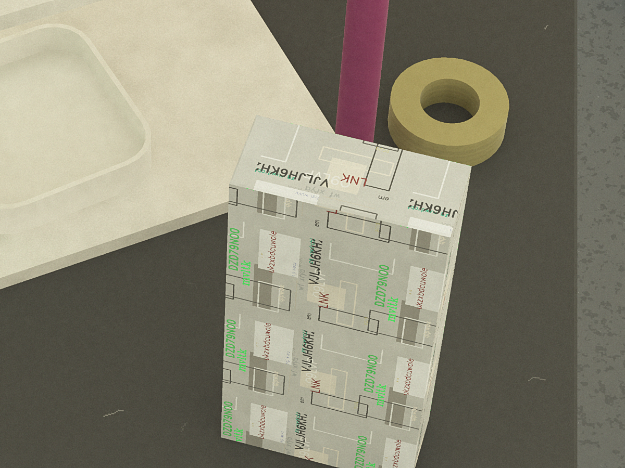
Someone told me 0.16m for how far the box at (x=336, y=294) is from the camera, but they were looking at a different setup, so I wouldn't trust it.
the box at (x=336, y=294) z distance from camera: 0.91m
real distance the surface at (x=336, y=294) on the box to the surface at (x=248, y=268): 0.039m
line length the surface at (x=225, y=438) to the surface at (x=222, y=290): 0.088m
